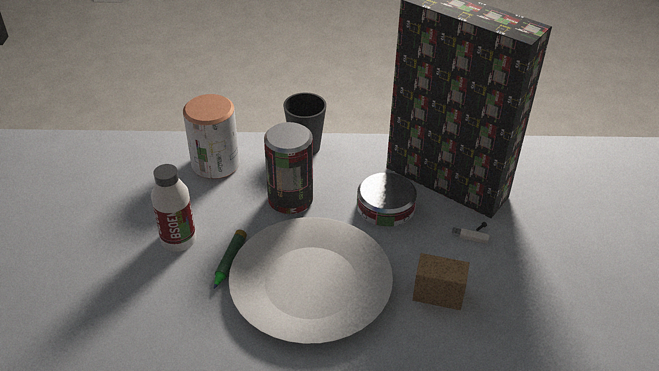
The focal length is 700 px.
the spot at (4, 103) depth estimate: 226.2 centimetres
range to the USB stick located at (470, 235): 96.2 centimetres
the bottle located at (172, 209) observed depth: 89.4 centimetres
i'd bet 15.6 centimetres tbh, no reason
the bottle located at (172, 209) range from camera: 89.4 centimetres
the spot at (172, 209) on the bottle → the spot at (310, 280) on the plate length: 20 centimetres
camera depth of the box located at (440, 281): 85.1 centimetres
